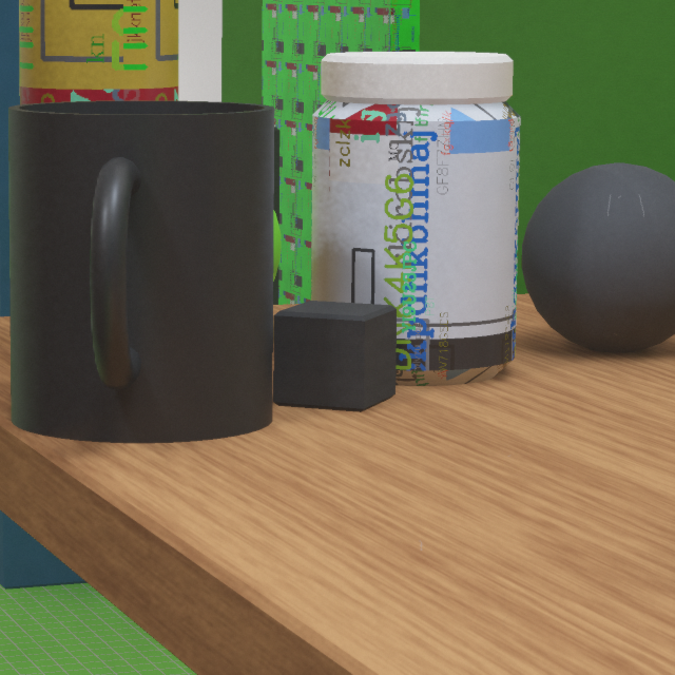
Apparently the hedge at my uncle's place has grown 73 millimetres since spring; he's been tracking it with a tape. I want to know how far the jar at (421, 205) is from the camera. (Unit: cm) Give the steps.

True size ≈ 6.7 cm
Endpoints: (311, 217), (517, 219)
Apparent size = √((517 − 311)² + (219 − 217)²) = 206 px
Focal length ≈ 2490 px
Depth = focal length × true size / apparent size = 2490 × 6.7 / 206 = 81.0 cm
